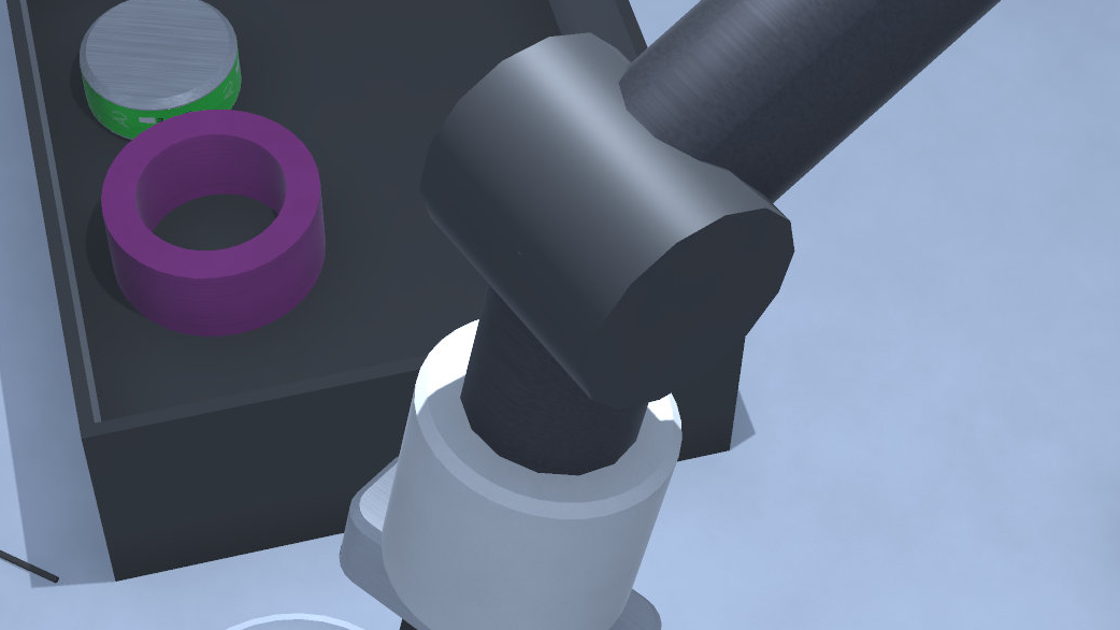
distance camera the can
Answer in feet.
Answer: 4.2
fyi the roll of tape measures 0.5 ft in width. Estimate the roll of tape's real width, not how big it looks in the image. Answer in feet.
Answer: 0.5
